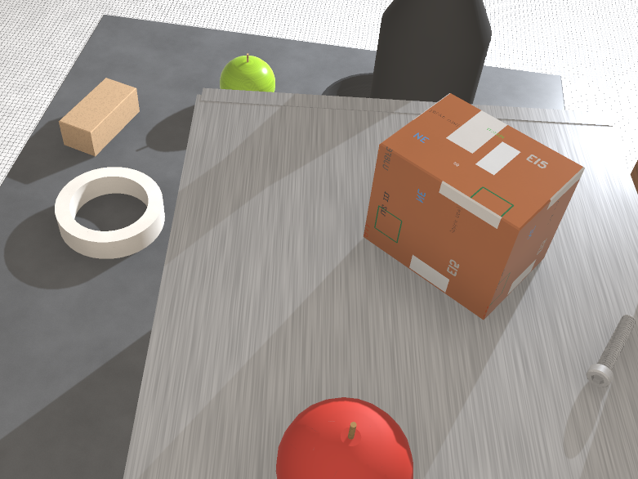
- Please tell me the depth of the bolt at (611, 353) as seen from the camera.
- 40.2 cm
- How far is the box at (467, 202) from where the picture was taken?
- 38.1 cm
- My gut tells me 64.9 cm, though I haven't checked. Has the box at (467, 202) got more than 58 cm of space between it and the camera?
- no
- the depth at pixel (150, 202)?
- 74.4 cm
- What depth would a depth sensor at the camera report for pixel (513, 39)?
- 224.2 cm
